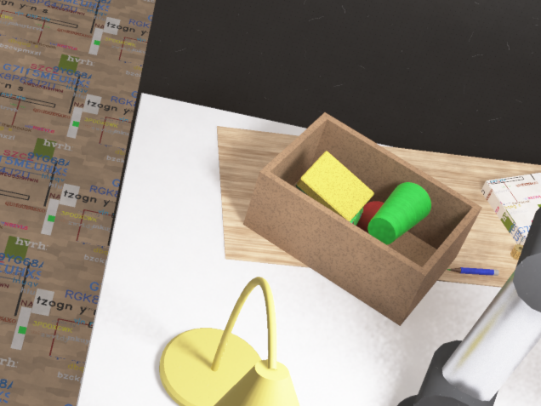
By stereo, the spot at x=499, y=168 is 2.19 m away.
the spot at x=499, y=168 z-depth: 2.19 m
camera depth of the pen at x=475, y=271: 1.98 m
